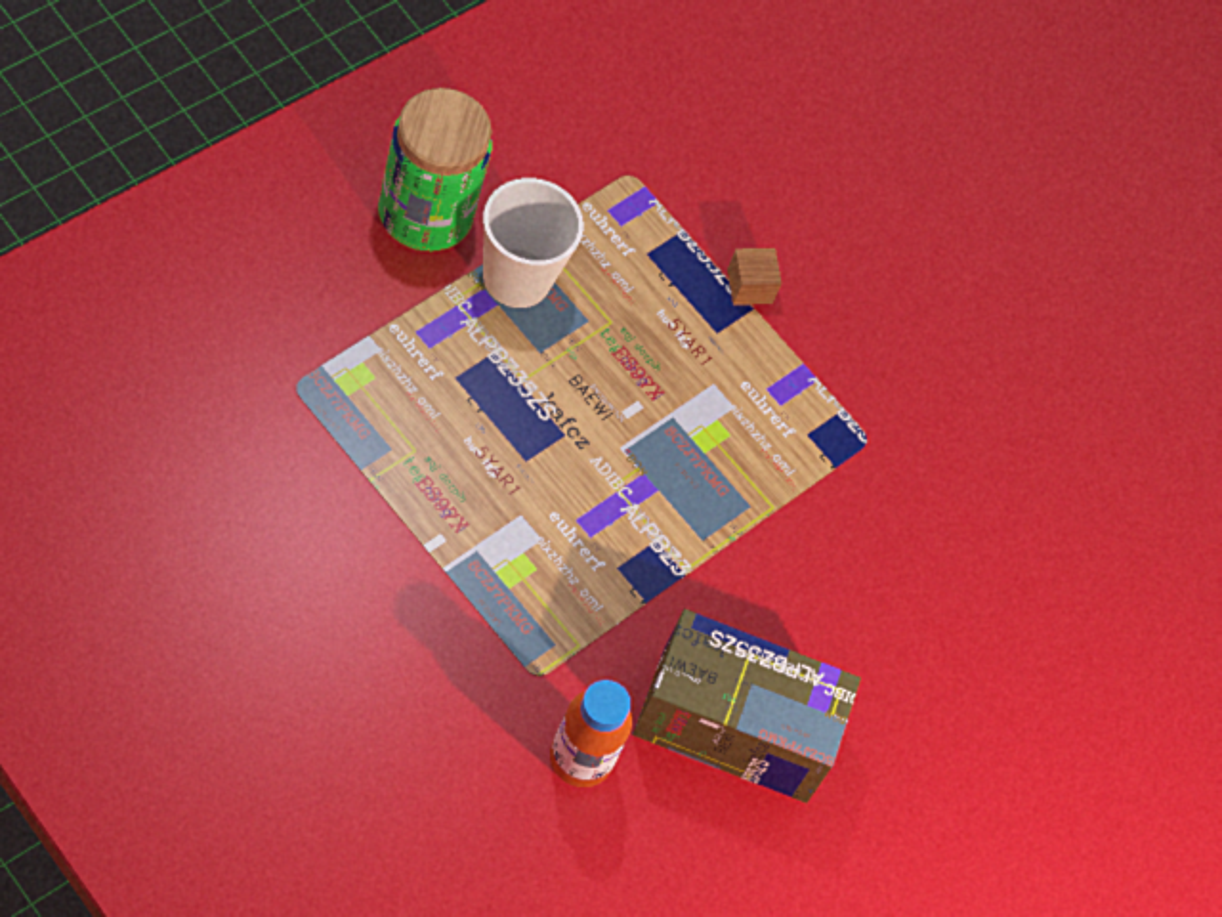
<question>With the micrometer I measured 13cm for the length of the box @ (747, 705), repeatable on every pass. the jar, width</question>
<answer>7cm</answer>
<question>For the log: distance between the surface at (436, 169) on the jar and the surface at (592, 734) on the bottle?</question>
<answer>I get 42cm.</answer>
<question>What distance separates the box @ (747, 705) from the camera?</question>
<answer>The depth is 192cm.</answer>
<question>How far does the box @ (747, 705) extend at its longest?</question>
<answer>It's 13cm.</answer>
